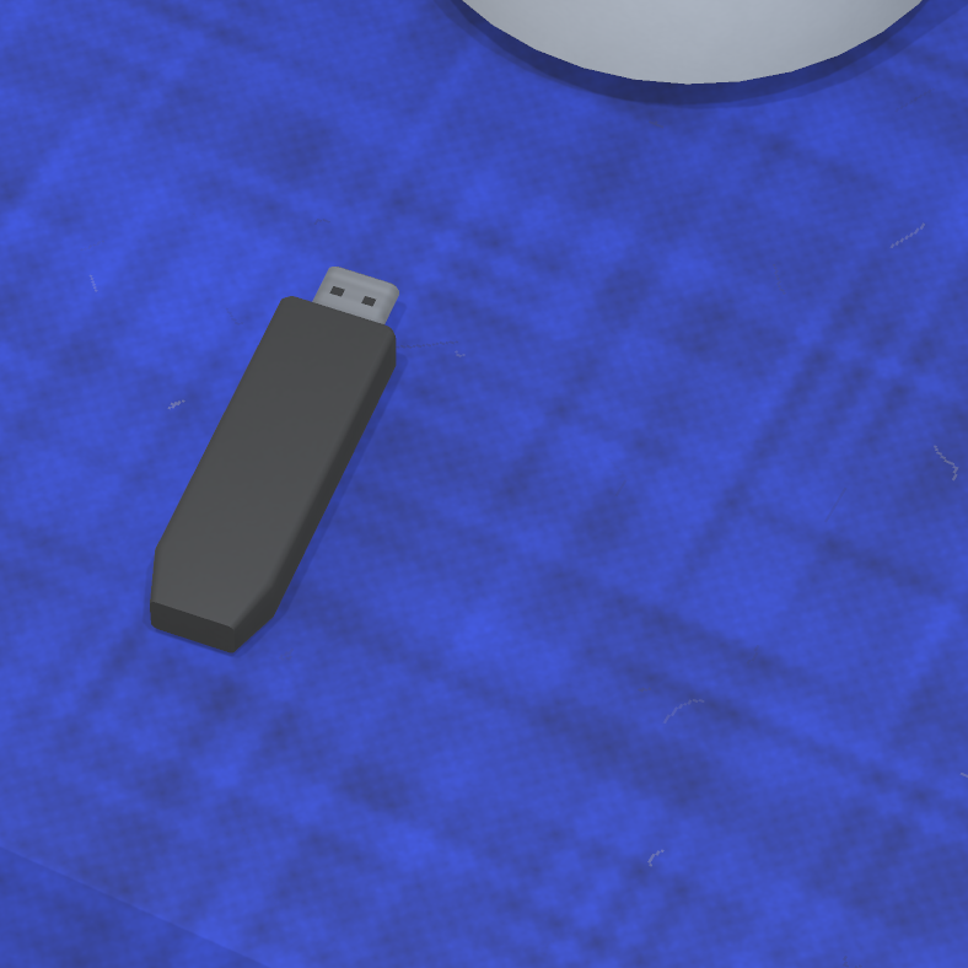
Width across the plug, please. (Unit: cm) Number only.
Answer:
1.4
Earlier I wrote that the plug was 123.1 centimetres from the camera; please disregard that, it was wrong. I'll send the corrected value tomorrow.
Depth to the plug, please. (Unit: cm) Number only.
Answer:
65.5
